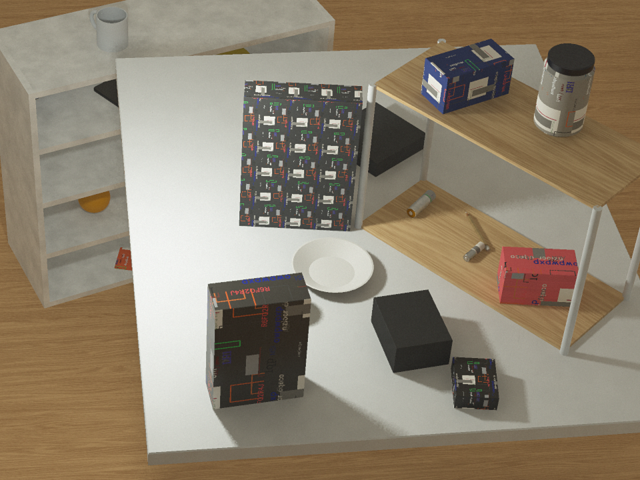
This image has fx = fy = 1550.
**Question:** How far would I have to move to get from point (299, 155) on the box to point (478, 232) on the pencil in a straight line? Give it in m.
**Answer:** 0.37

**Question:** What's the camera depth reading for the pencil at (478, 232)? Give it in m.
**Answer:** 2.85

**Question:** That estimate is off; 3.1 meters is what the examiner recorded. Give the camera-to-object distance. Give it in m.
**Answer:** 3.1

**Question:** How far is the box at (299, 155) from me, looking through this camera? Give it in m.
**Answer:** 2.97

